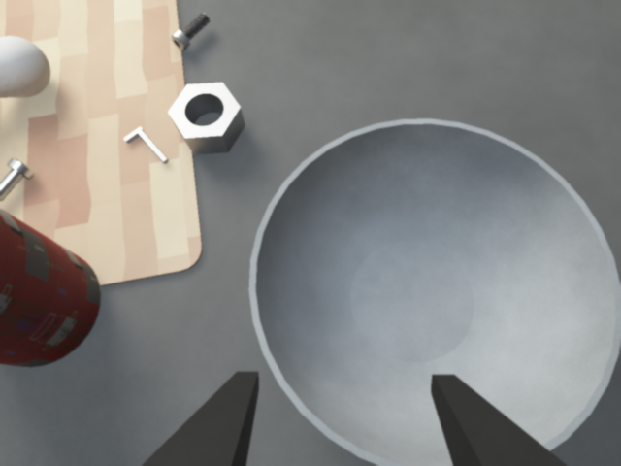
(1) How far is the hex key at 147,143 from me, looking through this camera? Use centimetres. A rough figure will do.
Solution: 30 cm
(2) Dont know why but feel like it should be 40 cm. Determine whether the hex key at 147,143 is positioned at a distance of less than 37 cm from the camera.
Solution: yep
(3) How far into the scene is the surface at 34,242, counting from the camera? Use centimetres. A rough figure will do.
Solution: 21 cm
